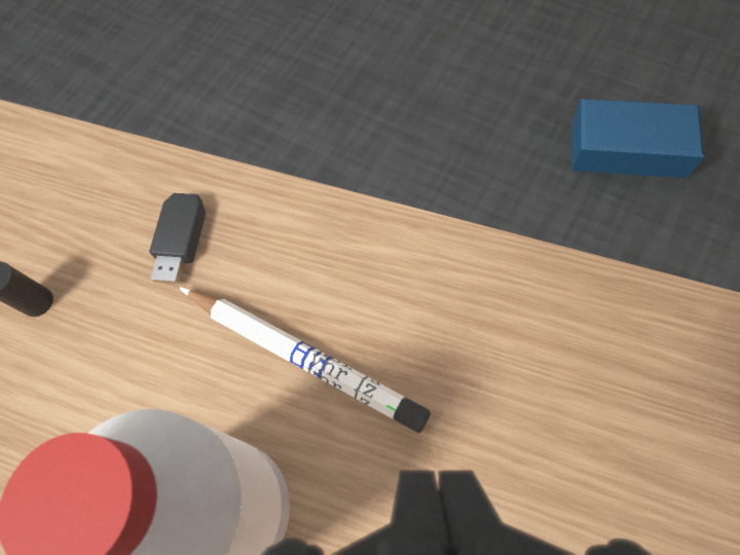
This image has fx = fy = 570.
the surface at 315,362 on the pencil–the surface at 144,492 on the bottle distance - 0.11m
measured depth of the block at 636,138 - 0.253m
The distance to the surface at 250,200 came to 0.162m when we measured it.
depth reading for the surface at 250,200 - 0.162m
